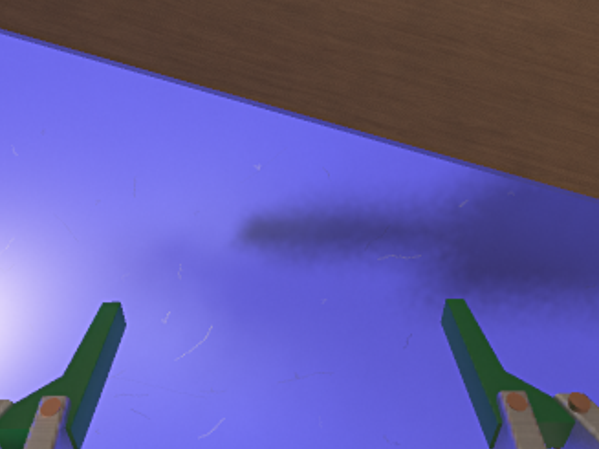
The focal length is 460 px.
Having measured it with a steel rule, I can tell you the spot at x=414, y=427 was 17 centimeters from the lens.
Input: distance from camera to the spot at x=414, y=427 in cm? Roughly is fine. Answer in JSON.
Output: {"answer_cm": 17}
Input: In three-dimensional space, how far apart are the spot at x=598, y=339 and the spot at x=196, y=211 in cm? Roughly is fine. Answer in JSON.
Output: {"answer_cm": 14}
